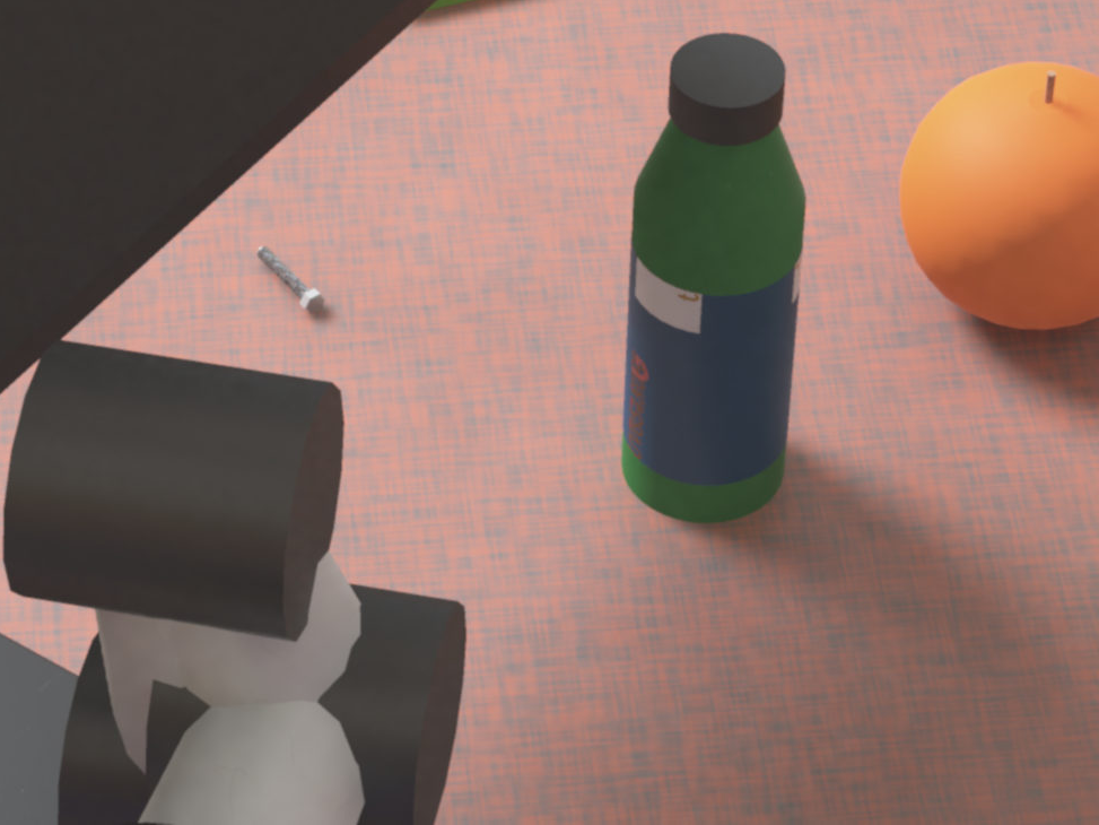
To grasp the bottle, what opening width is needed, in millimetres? That'd be about 45 mm.
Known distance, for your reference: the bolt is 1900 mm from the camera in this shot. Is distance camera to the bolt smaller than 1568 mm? nope
